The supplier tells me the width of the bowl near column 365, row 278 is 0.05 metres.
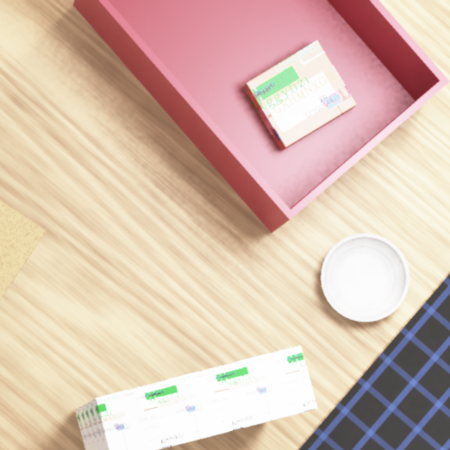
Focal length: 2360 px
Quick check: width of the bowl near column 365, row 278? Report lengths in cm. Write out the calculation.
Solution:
Physical span = 5.0 cm, as given
There's nothing to calculate: the width is 5.0 cm.
